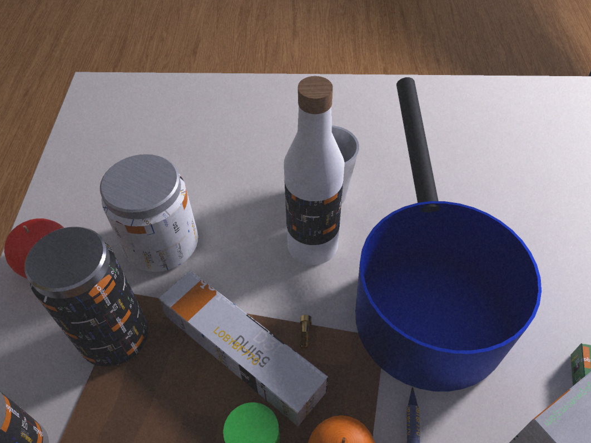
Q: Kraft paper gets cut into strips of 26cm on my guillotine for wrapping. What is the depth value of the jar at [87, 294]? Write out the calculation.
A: True span ~ 6.9 cm
Endpoints: (56, 321), (122, 270)
Span in the image = sqrt((122 - 56)**2 + (321 - 270)**2) = 83 px
Focal length ~ 550 px
Distance = focal length * true span / span in the image = 550 * 6.9 / 83 = 45.7 cm
